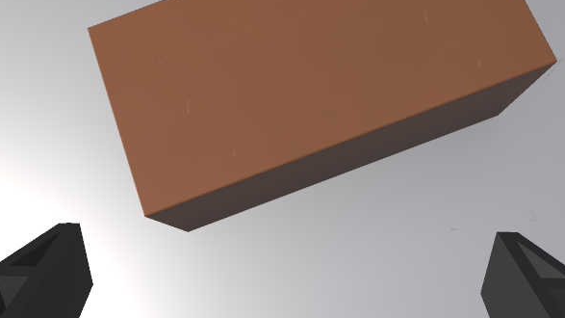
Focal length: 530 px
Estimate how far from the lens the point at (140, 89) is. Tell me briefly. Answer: 16.1 cm from the camera.
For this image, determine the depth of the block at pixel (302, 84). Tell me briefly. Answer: About 15.8 cm.
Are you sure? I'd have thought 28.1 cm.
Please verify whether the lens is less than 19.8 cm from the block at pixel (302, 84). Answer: yes
